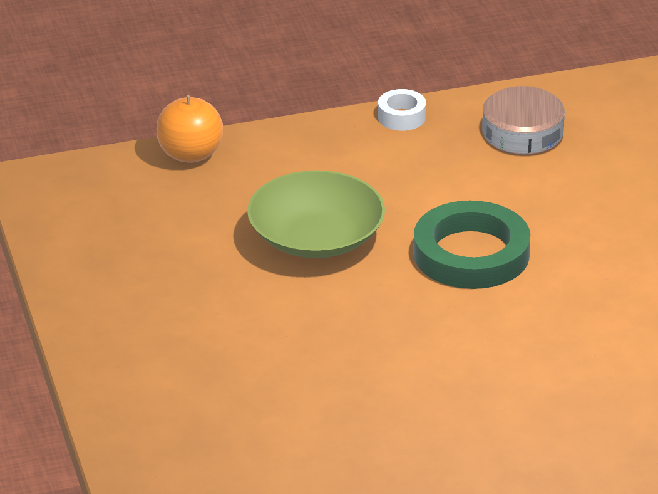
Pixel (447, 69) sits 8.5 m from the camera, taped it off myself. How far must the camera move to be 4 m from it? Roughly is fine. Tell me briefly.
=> That comes to 4.5 m.
